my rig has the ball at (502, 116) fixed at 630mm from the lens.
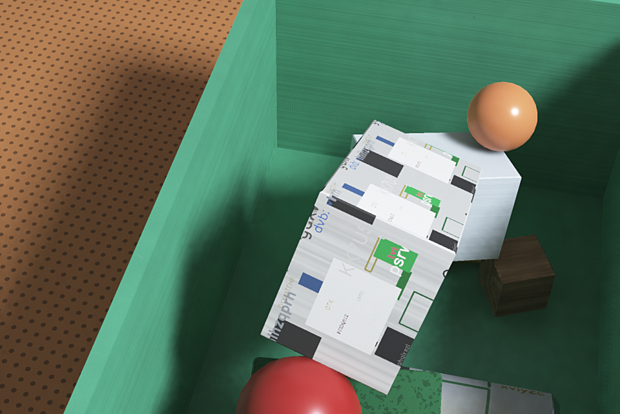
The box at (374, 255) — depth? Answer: The camera is 476mm from the box at (374, 255).
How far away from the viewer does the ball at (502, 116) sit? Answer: You said it's 630mm.
